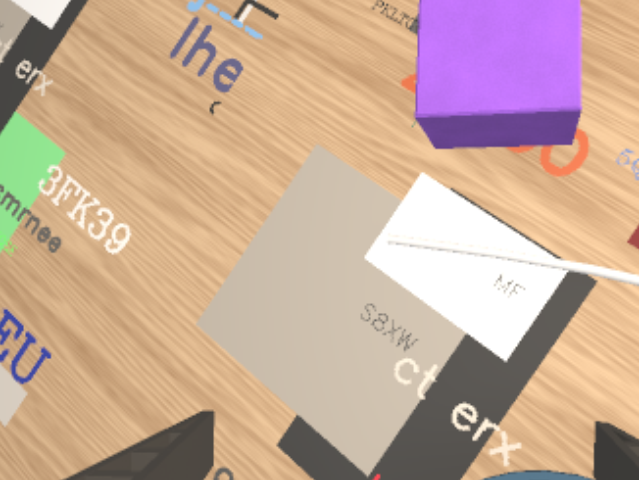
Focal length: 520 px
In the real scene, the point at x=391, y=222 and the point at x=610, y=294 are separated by 10.1 cm, point to point.
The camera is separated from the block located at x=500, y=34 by 18.5 cm.
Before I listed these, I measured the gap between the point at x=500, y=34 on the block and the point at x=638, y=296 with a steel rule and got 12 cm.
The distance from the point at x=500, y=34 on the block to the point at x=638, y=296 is 12 cm.
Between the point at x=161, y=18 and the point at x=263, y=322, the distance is 18.4 cm.
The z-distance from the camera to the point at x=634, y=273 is 19.9 cm.
